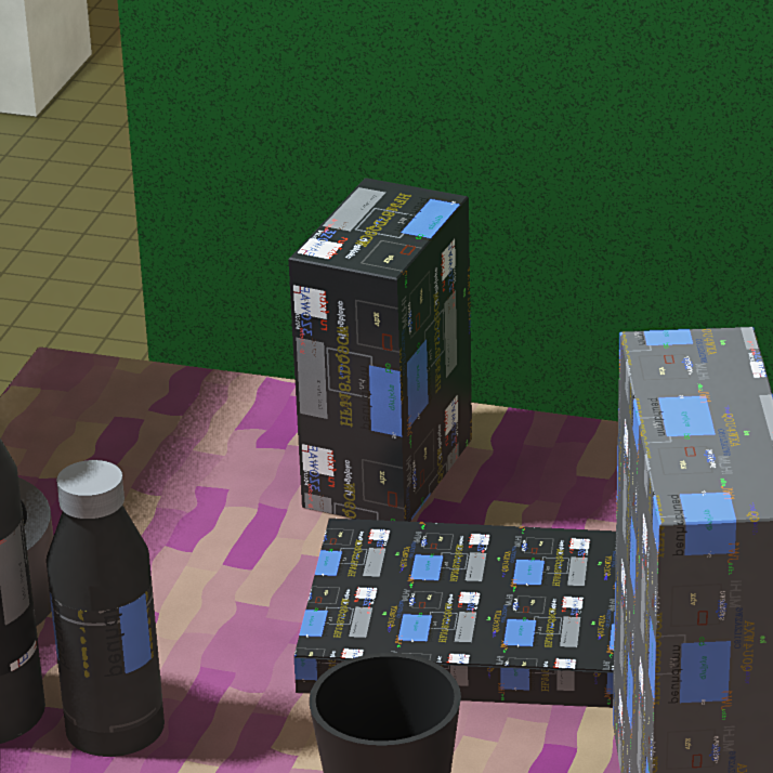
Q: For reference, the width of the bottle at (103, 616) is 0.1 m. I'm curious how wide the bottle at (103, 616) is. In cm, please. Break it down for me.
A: Actual size ≈ 10.0 cm, as given
Answer: 10.0 cm
